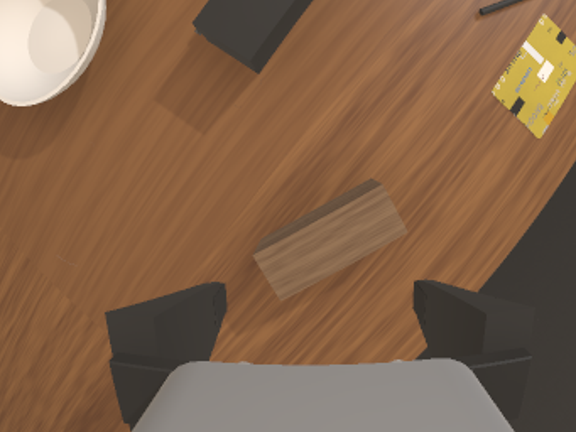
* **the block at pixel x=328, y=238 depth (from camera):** 22.7 cm
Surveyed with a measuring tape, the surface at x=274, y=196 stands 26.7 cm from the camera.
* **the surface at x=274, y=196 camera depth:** 26.7 cm
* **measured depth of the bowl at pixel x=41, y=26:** 24.9 cm
